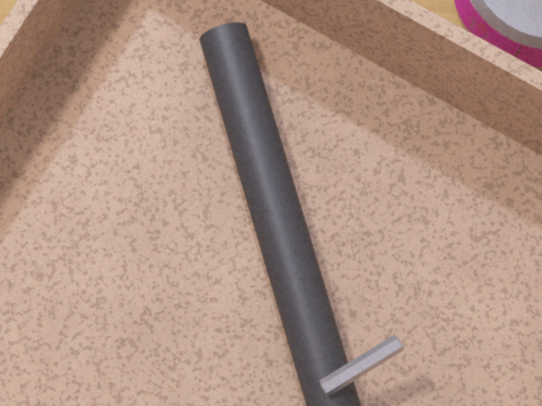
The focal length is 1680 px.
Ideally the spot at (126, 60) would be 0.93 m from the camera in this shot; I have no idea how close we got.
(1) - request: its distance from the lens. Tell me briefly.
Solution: 0.843 m.
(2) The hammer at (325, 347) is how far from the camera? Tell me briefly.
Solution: 0.787 m.
